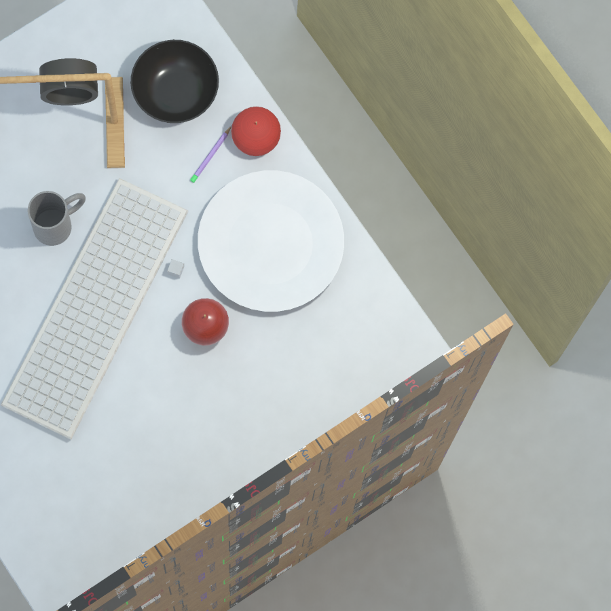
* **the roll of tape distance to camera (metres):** 3.73
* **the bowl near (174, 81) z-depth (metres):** 3.85
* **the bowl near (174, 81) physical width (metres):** 0.15
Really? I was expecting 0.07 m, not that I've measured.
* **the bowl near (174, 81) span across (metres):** 0.15
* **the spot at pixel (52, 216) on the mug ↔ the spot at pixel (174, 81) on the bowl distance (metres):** 0.32
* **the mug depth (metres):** 3.79
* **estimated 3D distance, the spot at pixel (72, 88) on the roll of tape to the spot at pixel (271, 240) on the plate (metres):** 0.42
